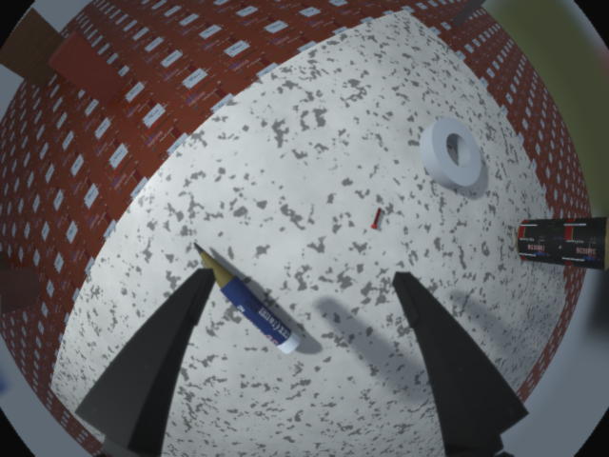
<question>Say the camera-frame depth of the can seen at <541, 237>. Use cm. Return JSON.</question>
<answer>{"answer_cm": 14.1}</answer>
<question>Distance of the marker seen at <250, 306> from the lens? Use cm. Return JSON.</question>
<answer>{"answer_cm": 13.7}</answer>
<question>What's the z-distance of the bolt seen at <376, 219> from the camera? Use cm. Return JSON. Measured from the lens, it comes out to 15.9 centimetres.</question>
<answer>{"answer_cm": 15.9}</answer>
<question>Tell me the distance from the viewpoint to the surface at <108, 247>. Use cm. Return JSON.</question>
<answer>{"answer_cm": 14}</answer>
